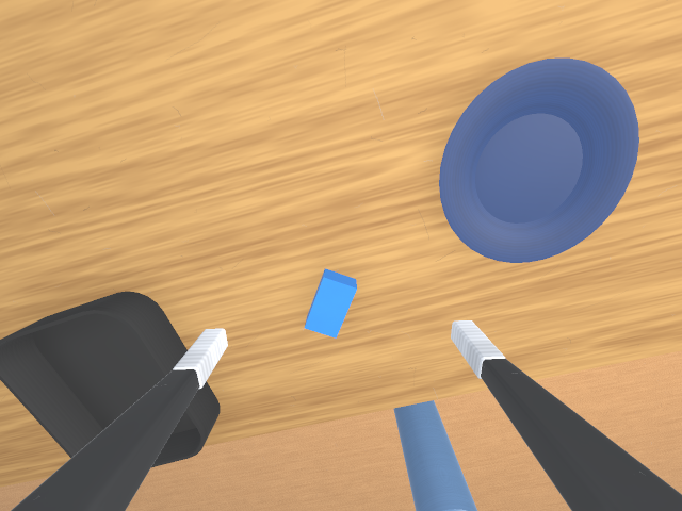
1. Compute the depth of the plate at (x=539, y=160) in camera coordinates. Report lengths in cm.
24.5 cm.
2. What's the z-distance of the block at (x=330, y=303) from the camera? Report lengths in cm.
26.8 cm.
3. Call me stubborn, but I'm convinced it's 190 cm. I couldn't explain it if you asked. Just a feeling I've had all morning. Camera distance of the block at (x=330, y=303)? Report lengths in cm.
26.8 cm.
